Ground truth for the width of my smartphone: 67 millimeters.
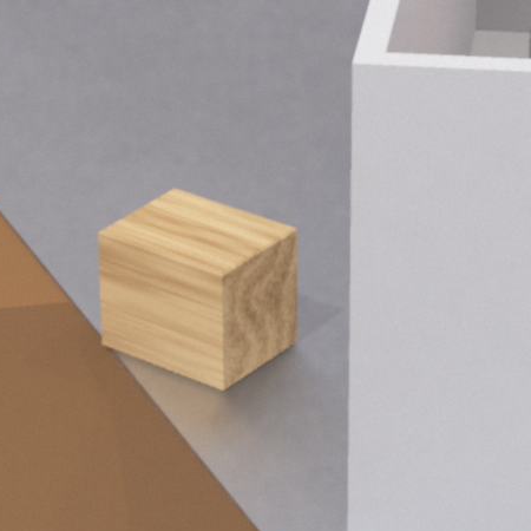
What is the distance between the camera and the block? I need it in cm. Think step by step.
Real size ≈ 5.4 cm
Edges: (99, 256), (296, 321)
Apparent size = √((296 - 99)² + (321 - 256)²) = 207 px
Focal length ≈ 2860 px
Depth = focal length × real size / apparent size = 2860 × 5.4 / 207 = 74.6 cm
